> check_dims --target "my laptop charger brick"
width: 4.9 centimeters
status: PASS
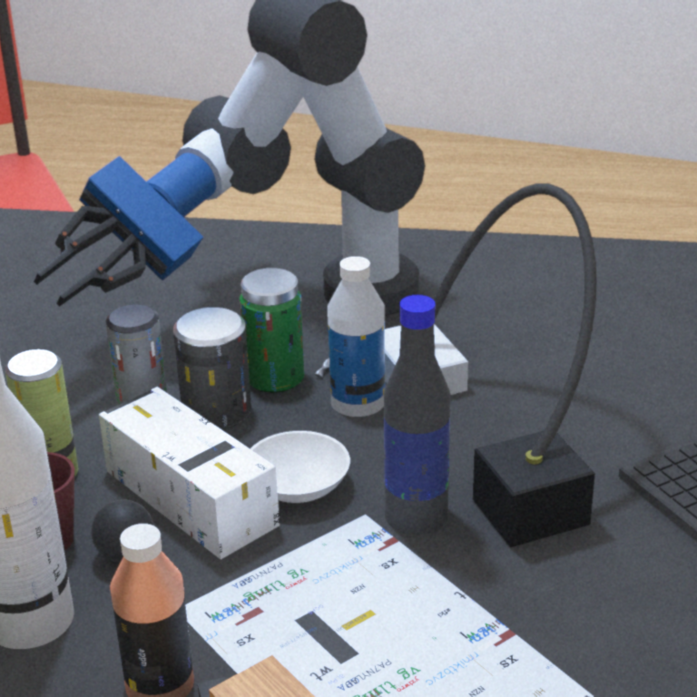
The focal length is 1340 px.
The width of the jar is 5.9 centimeters.
